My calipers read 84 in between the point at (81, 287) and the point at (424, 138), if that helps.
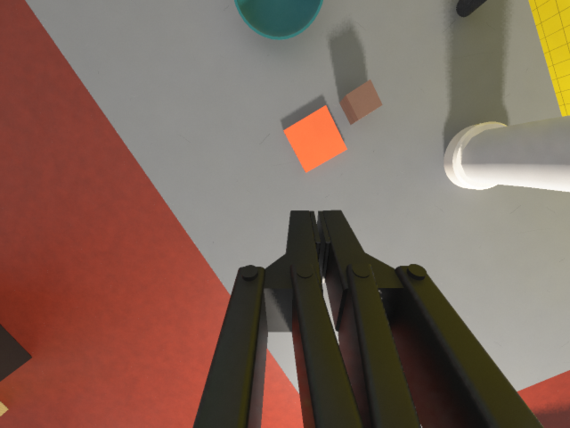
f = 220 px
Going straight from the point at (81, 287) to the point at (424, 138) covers 84 in.
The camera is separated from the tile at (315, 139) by 14.3 in.
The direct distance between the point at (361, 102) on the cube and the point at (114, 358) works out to 91.3 in.
